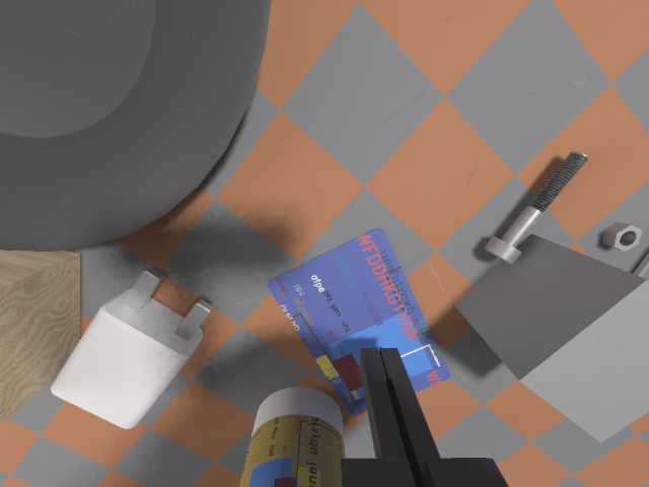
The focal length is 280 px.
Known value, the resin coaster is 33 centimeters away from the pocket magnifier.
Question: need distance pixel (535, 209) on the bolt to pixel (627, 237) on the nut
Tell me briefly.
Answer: Somewhere around 4.7 centimeters.

